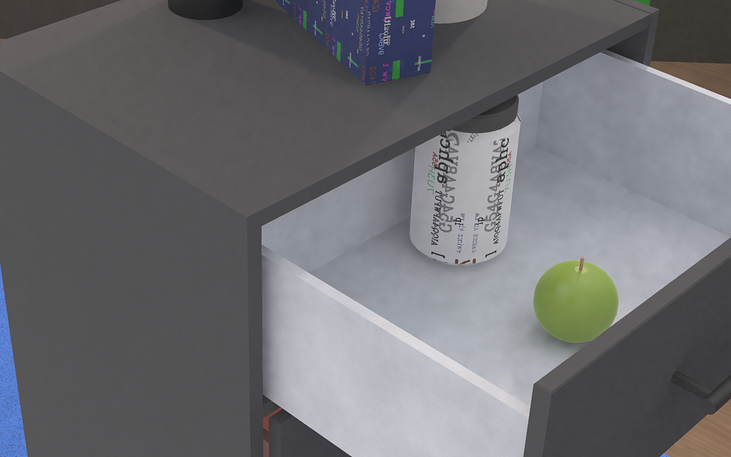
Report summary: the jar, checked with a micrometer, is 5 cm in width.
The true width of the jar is 5 cm.
